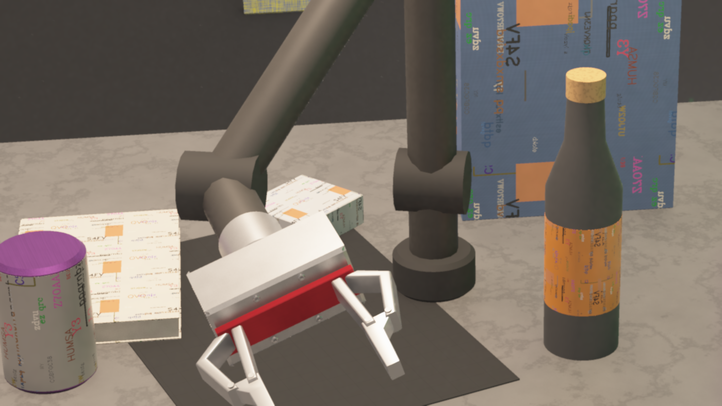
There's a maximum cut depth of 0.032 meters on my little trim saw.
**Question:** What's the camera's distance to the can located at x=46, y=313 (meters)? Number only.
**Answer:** 1.5

